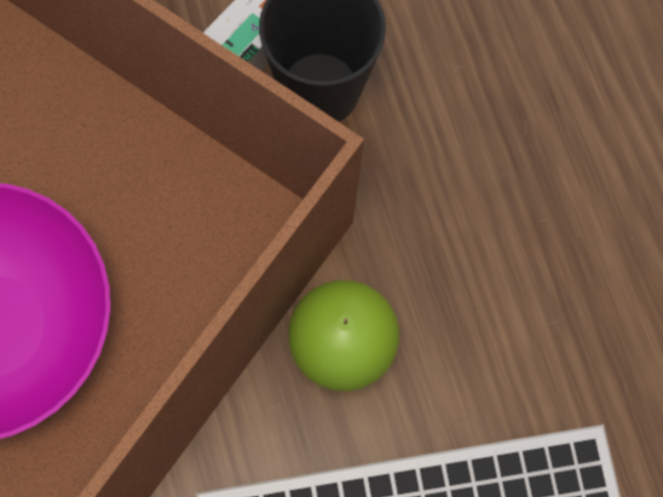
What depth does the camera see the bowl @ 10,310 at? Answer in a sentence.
The depth at the bowl @ 10,310 is 92.5cm.
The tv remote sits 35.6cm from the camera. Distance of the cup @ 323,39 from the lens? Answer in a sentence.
The camera sees the cup @ 323,39 at a depth of 97.8cm.
